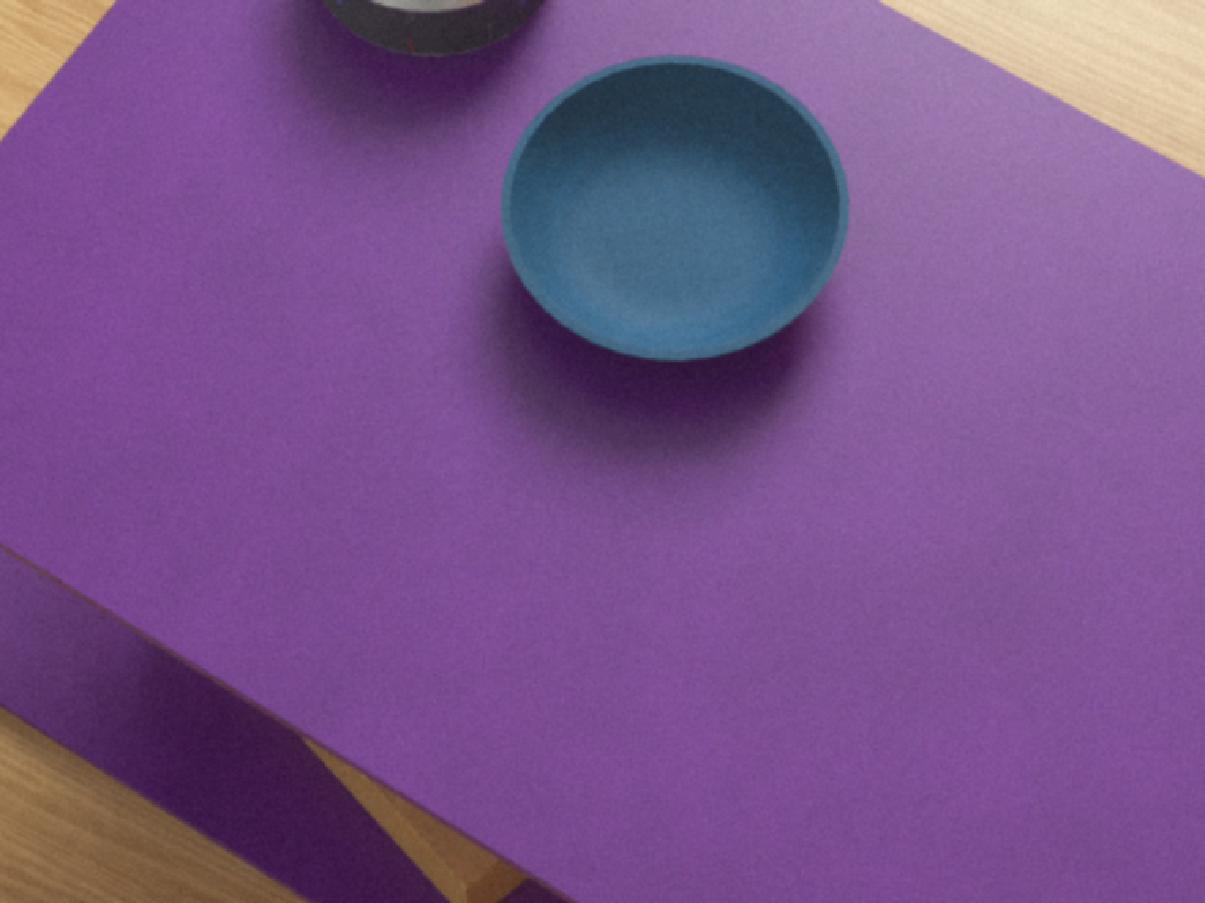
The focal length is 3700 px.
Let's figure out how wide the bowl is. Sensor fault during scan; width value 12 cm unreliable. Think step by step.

Distance from the camera ≈ 115.9 cm
Edge pixels: (501, 207), (848, 207)
Size in pixels = 848 - 501 = 347 px
Physical size = distance from the camera * size in pixels / focal length = 115.9 * 347 / 3700 = 10.9 cm
